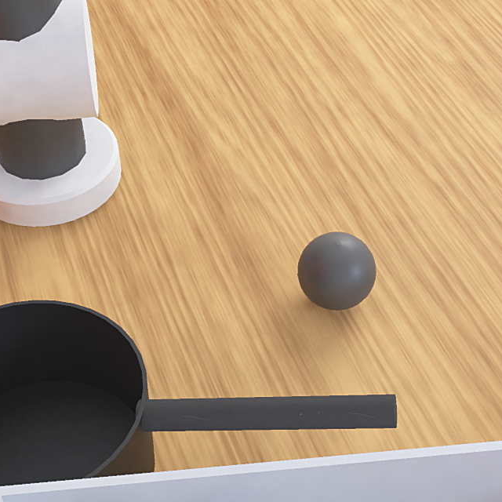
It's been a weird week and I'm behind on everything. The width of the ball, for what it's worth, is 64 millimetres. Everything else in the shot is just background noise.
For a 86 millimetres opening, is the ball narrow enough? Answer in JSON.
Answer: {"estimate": true}
